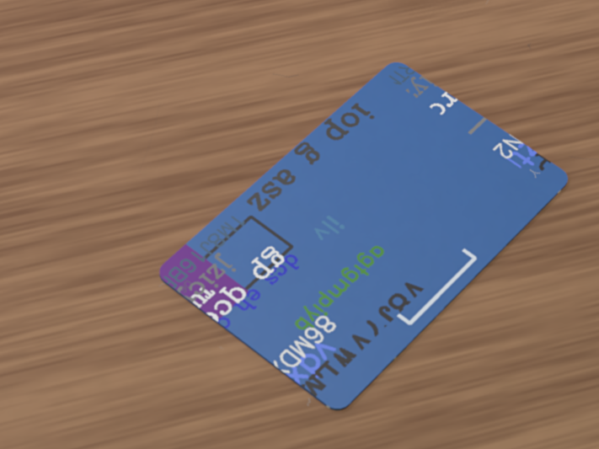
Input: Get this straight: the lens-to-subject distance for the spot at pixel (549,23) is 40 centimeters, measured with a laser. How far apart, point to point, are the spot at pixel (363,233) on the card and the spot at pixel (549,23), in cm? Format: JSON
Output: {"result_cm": 7}
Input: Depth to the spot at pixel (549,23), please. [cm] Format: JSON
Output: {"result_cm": 40}
